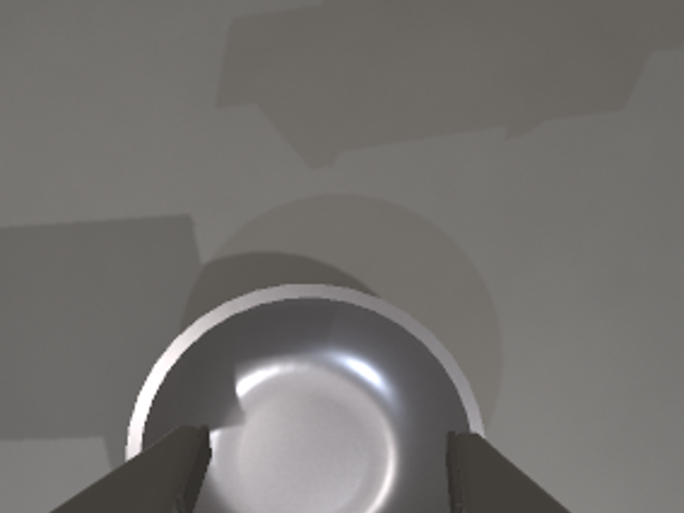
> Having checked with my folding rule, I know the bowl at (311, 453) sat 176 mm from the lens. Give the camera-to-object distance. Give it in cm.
17.6 centimeters.
